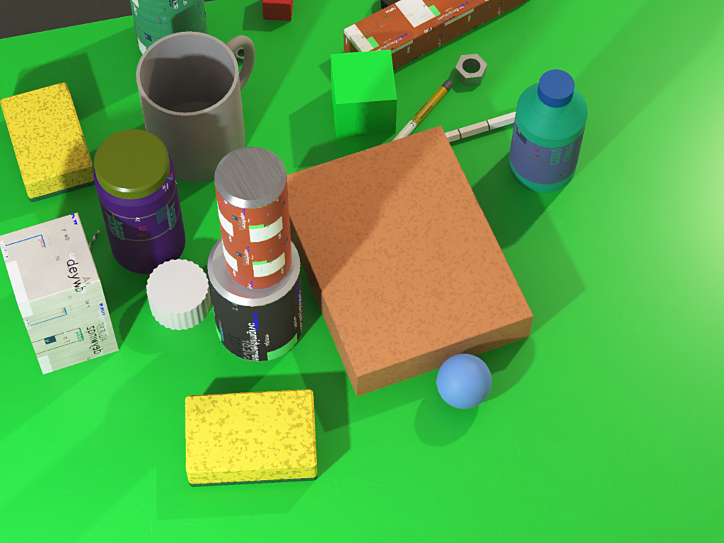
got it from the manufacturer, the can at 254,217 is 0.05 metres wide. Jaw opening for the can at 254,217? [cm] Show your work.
Physical size ≈ 5.0 cm (your figure)
Answer: 5.0 cm
